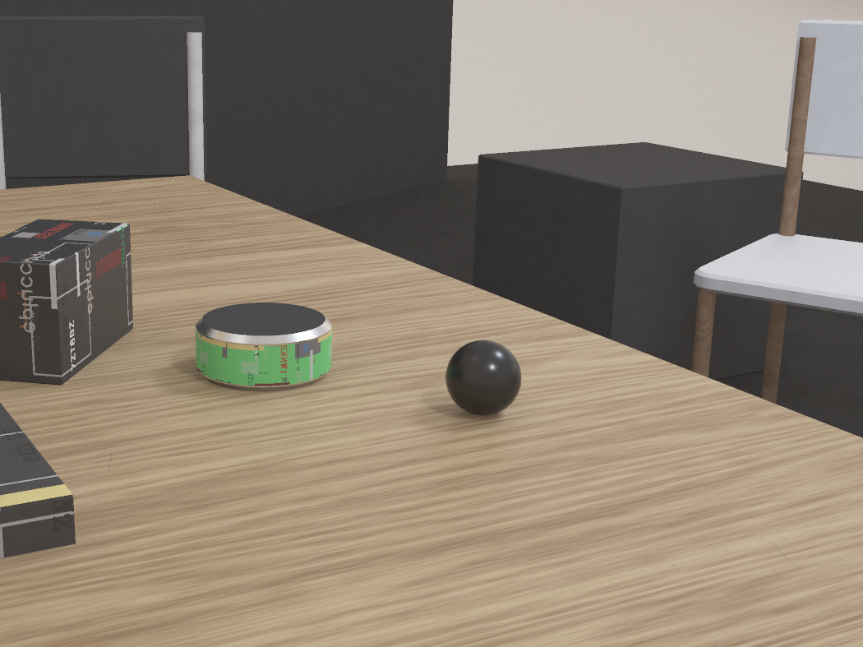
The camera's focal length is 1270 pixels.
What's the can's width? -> approximately 8.3cm
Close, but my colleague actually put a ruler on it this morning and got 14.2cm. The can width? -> 14.2cm
